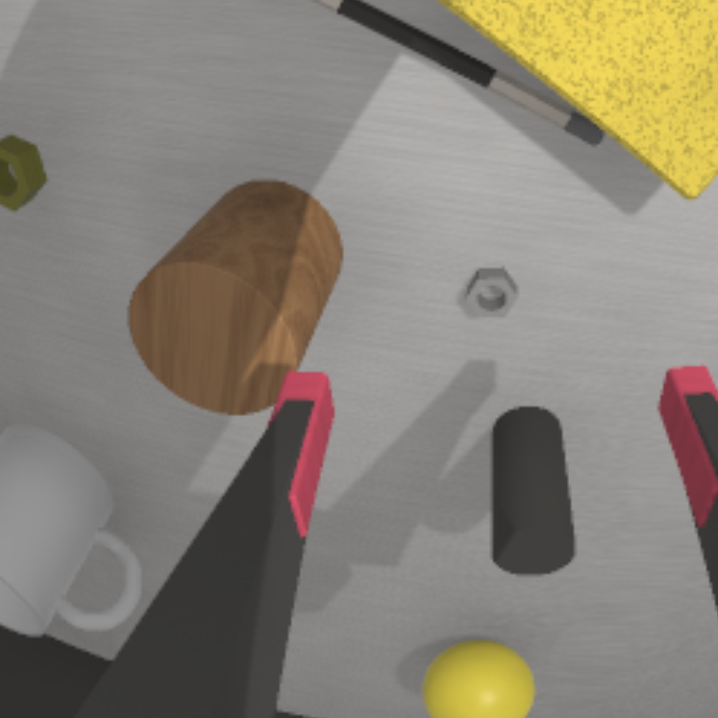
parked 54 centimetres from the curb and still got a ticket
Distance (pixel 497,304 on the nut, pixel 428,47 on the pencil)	10 centimetres.
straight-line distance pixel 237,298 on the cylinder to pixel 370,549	21 centimetres.
